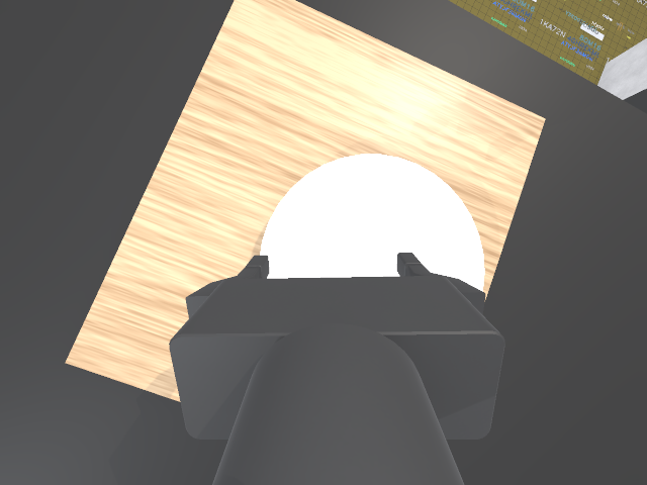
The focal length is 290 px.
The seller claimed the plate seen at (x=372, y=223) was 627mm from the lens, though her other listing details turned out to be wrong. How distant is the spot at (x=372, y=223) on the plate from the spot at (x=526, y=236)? Estimated: 153mm.
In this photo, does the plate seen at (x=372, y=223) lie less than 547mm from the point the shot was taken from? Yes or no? yes
